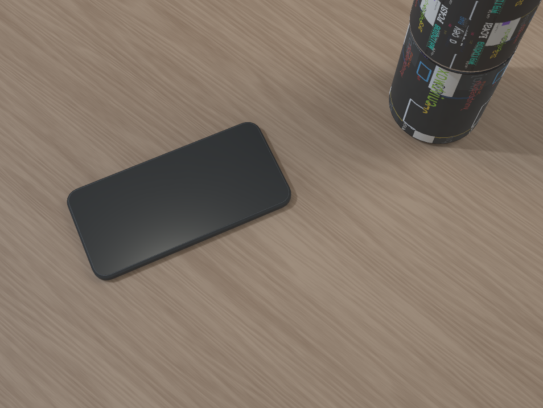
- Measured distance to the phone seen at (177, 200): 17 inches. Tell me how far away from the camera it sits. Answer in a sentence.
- The depth of the phone seen at (177, 200) is 17 inches.
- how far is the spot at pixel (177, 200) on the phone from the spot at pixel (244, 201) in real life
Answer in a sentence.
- The spot at pixel (177, 200) on the phone and the spot at pixel (244, 201) are 1.5 inches apart.
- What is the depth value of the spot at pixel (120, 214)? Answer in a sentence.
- Seen from the camera, the spot at pixel (120, 214) lies at a depth of 16.9 inches.
